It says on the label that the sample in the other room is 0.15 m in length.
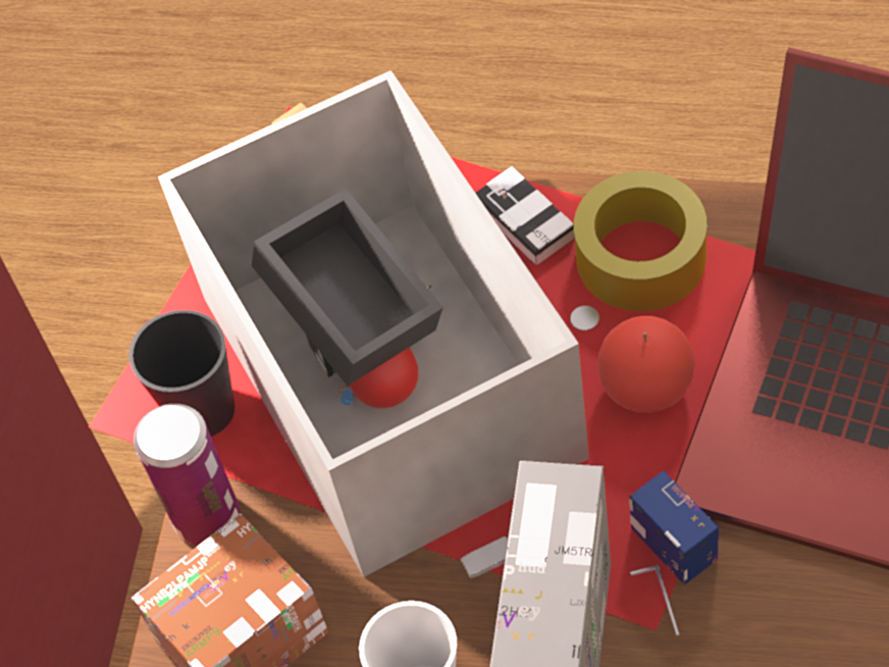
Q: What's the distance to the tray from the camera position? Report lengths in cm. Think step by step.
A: Physical size ≈ 13.4 cm
Endpoints: (293, 218), (399, 352)
Size in pixels = √((399 − 293)² + (352 − 218)²) = 171 px
Focal length ≈ 1960 px
Distance from the camera = focal length × physical size / size in pixels = 1960 × 13.4 / 171 = 153.6 cm
